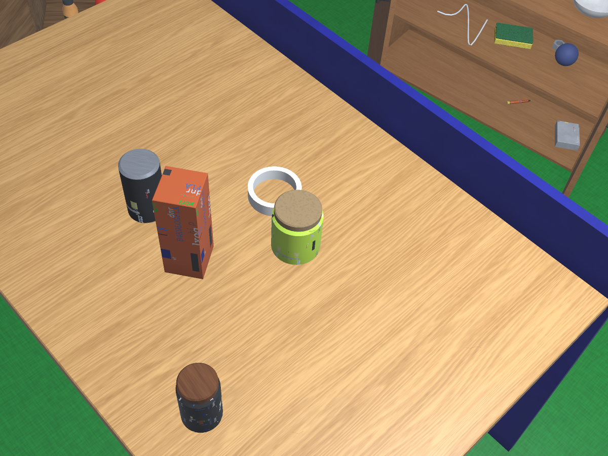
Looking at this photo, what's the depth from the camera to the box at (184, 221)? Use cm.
~109 centimetres.
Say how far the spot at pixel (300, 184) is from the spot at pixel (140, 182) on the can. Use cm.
~28 centimetres.
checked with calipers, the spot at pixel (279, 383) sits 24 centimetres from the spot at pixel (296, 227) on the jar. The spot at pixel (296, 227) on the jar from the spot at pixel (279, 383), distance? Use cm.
24 centimetres.
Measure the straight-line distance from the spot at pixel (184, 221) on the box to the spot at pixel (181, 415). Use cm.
~28 centimetres.
